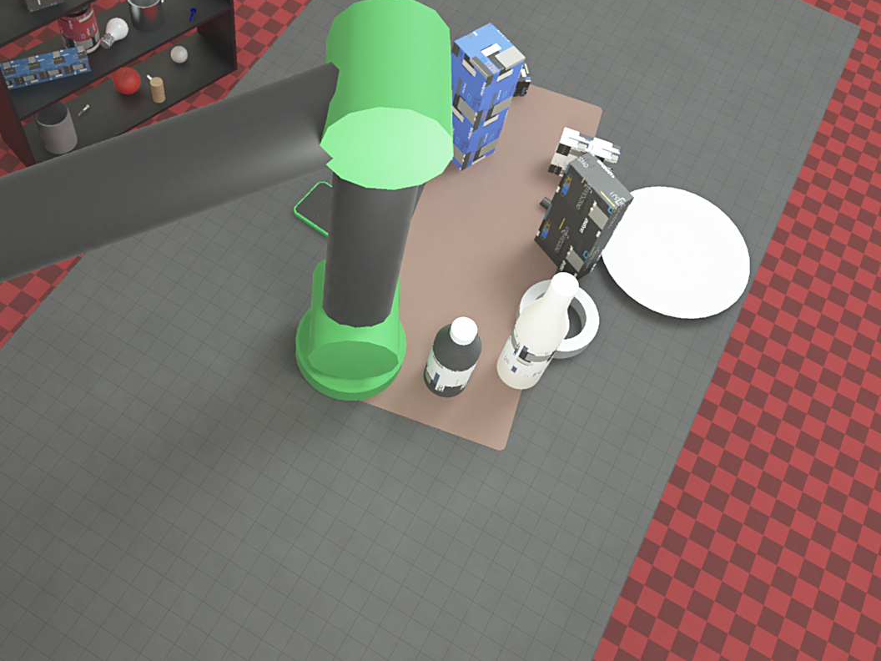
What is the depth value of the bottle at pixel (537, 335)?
111.3 centimetres
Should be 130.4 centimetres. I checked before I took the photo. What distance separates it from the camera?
130.4 centimetres
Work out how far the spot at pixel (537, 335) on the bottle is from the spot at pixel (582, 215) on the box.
23.6 centimetres
